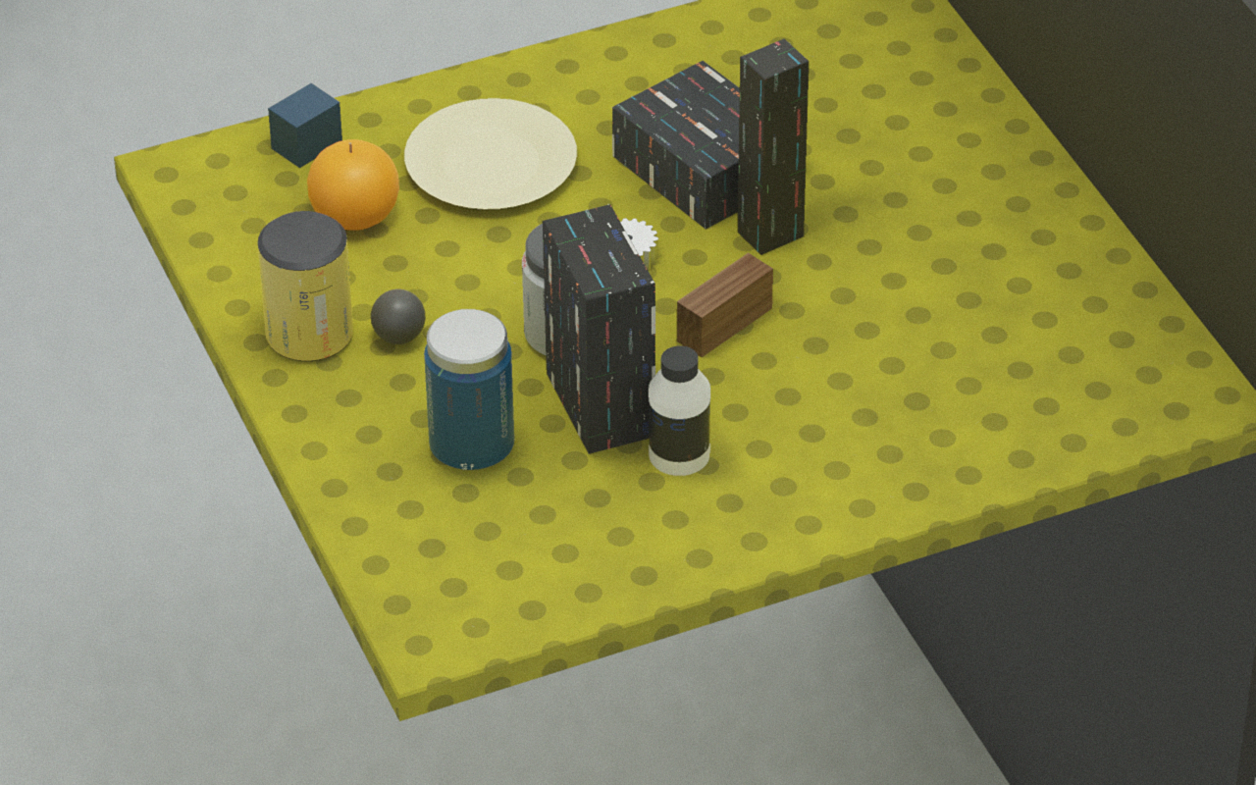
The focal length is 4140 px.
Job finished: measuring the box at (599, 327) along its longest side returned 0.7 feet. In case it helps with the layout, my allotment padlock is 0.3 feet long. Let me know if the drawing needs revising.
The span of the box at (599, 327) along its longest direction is 0.7 feet.
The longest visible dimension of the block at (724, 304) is 0.3 feet.
